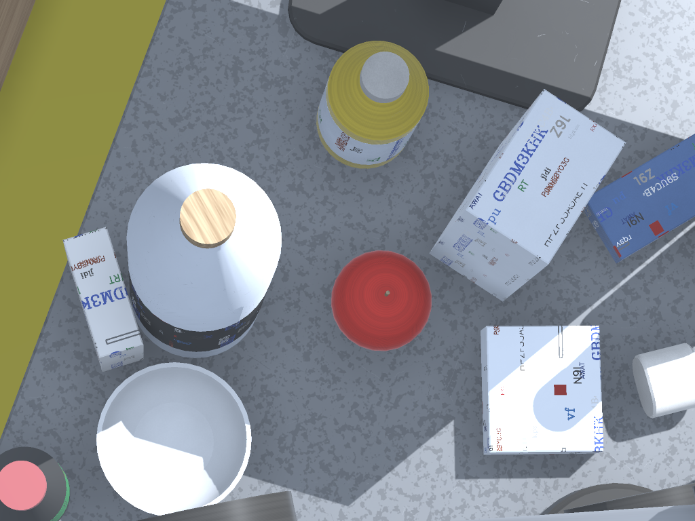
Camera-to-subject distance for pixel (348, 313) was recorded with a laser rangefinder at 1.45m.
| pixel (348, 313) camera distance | 1.45m |
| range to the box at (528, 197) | 1.34m |
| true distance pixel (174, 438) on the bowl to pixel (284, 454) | 0.07m |
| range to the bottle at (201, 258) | 1.21m |
